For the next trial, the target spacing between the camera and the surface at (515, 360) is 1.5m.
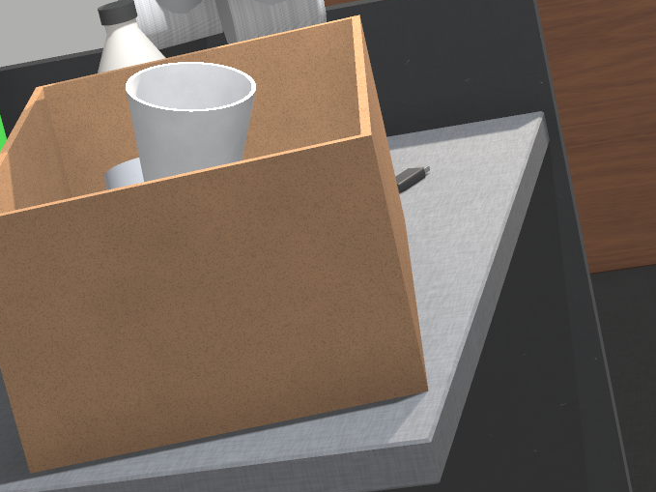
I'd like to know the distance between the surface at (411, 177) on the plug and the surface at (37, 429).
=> About 0.54m
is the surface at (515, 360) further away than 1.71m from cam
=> Yes
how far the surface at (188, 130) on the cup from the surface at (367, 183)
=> About 0.2m
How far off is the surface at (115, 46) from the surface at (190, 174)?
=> About 0.42m
